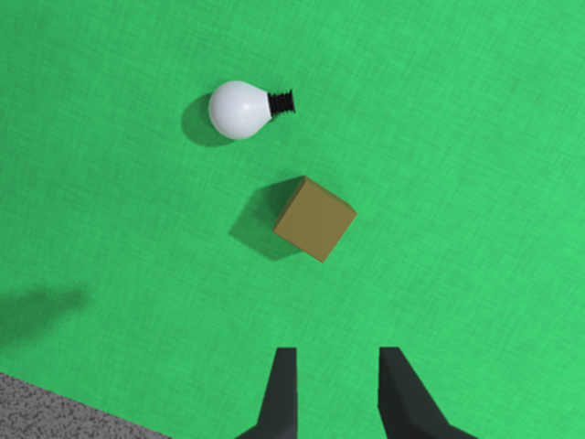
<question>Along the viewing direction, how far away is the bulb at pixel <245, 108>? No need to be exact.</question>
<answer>Around 0.22 m</answer>
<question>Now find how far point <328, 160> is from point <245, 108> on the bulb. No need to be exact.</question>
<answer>Around 0.08 m</answer>
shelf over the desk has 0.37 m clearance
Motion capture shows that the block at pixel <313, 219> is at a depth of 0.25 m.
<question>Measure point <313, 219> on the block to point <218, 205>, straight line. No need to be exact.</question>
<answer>Around 0.09 m</answer>
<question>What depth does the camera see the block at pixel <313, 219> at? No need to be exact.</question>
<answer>0.25 m</answer>
